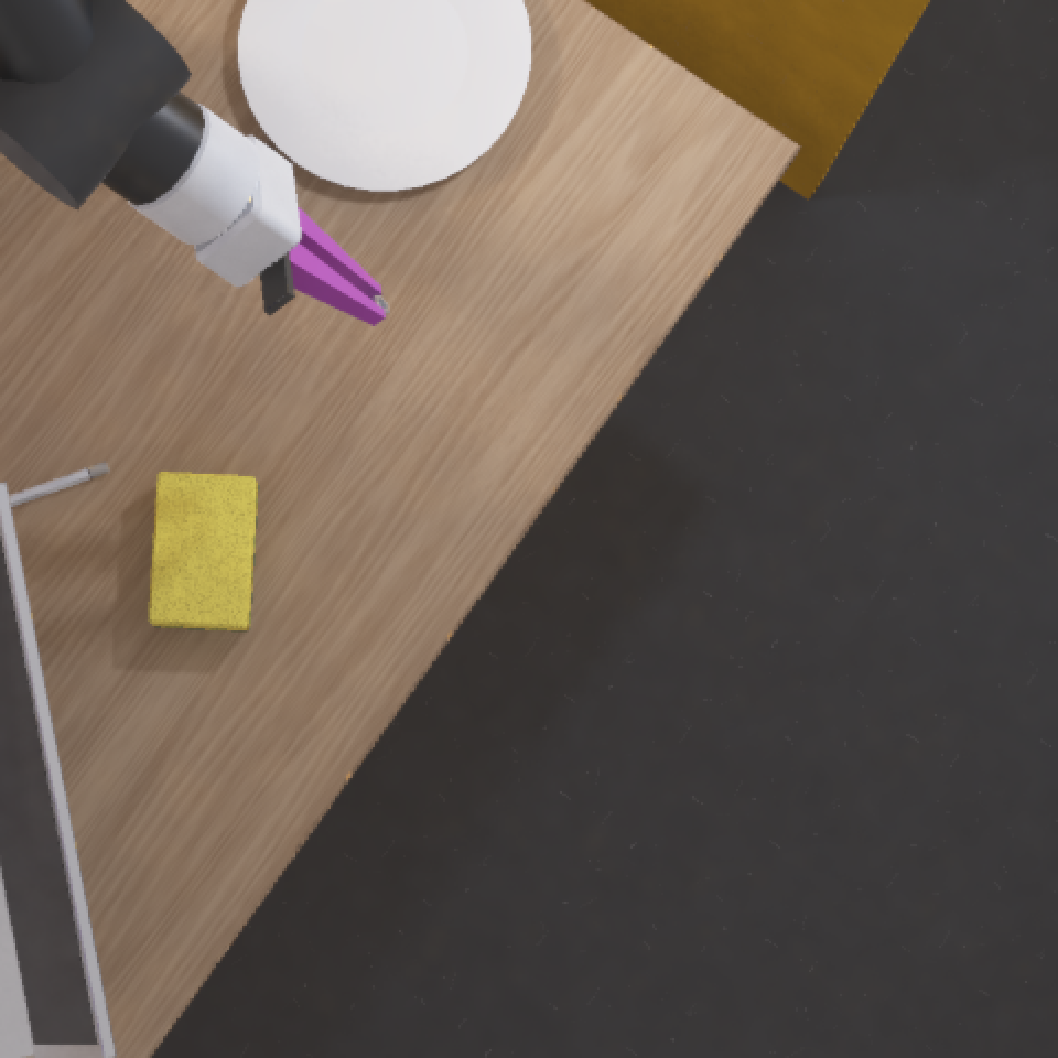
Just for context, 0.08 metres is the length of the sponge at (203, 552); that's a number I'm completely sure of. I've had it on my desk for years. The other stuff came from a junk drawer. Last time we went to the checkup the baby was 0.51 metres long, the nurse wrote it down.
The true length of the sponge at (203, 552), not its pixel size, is 0.08 metres.
